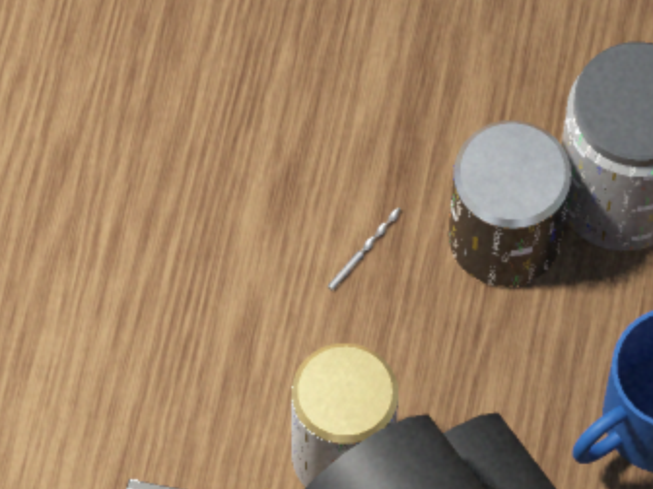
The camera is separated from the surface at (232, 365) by 2.76 m.
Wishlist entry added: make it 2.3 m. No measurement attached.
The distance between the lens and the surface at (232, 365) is 2.76 m.
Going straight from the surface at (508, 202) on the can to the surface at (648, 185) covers 0.09 m.
